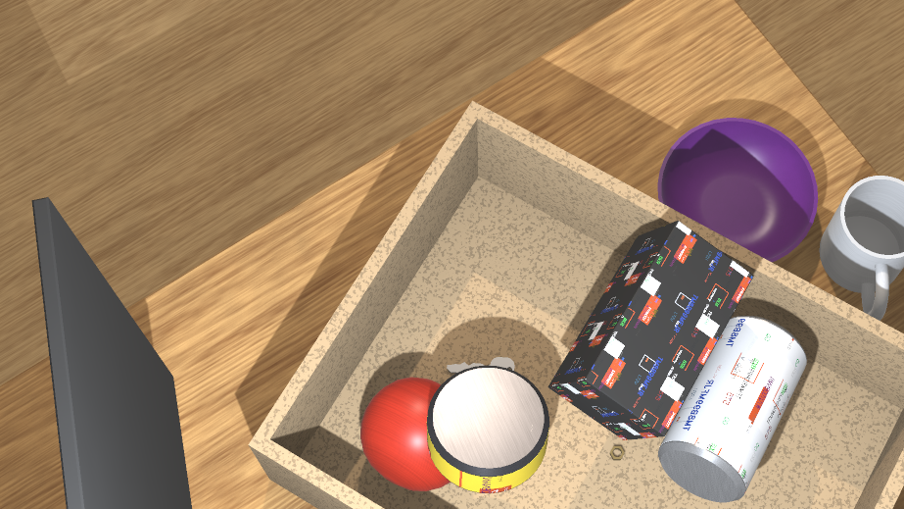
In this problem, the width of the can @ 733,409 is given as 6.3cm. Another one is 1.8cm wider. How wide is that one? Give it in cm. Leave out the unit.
8.1
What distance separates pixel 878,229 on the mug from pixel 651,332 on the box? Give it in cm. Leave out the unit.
28.9
